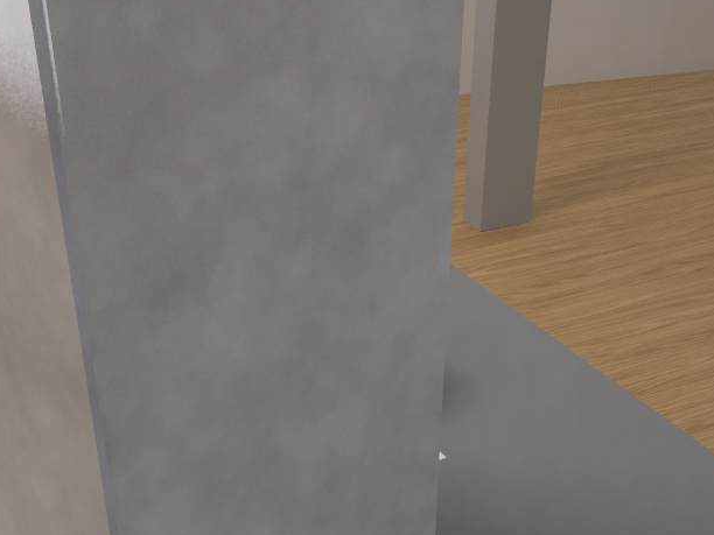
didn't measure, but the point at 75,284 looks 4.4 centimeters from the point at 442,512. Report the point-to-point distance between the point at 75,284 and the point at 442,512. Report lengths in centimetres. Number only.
40
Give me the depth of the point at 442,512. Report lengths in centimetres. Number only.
64.5
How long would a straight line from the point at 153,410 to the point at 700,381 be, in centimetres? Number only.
204.7
